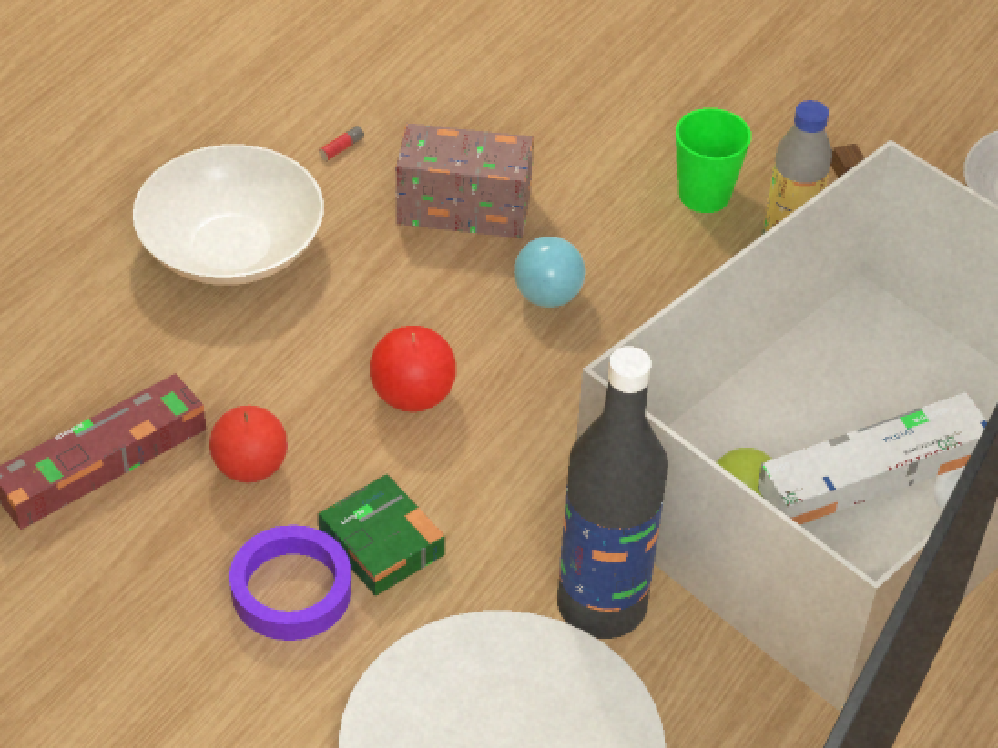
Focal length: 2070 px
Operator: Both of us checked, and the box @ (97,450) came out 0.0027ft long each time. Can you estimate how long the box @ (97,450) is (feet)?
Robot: It looks closer to 0.6ft, so I'd double-check that 0.0027ft.
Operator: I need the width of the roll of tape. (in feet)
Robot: 0.3ft
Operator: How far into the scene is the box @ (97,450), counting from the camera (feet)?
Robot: 5.9ft
